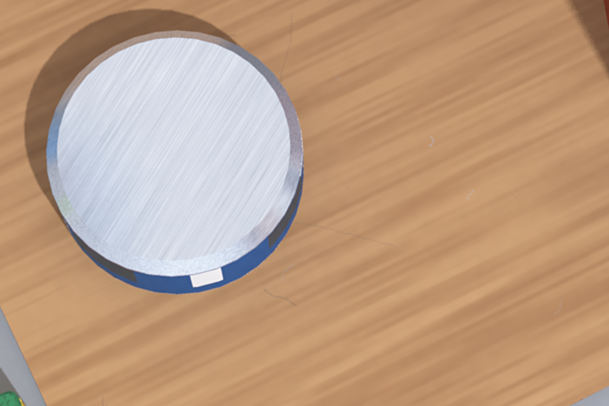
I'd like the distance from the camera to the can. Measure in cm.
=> ~68.2 cm.
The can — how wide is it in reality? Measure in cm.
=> ~8.4 cm.
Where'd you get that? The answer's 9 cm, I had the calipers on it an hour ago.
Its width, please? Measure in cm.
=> 9 cm.
